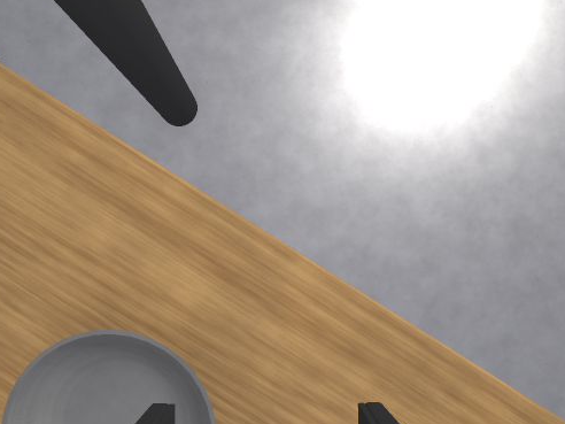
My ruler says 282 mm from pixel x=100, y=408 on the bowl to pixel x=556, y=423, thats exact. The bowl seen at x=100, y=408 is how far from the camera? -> The distance between the lens and the bowl seen at x=100, y=408 is 239 mm.
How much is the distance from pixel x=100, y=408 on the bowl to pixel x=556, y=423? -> Between pixel x=100, y=408 on the bowl and pixel x=556, y=423, the distance is 282 mm.
